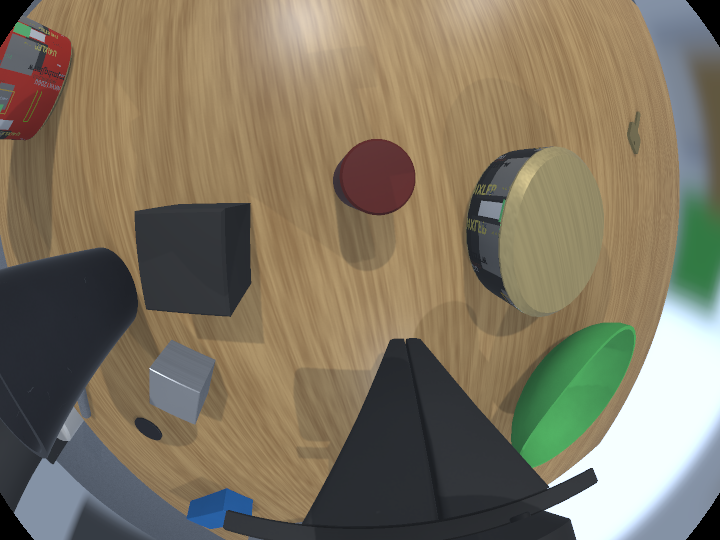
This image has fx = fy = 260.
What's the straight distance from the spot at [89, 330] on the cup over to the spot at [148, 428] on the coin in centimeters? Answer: 12.8 cm
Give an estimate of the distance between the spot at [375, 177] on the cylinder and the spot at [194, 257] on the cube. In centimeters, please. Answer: 6.3 cm
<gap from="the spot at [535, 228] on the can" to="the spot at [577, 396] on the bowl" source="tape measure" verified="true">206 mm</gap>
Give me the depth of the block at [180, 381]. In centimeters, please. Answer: 8.7 cm
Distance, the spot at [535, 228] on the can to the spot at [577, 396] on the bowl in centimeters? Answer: 20.6 cm
